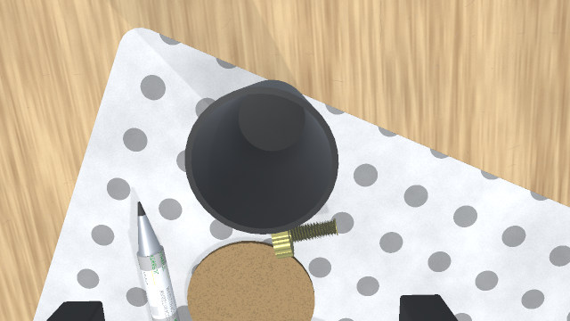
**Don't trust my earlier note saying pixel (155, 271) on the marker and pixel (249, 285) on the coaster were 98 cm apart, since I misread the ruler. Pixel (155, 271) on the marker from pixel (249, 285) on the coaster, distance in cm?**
Around 6.7 centimeters.

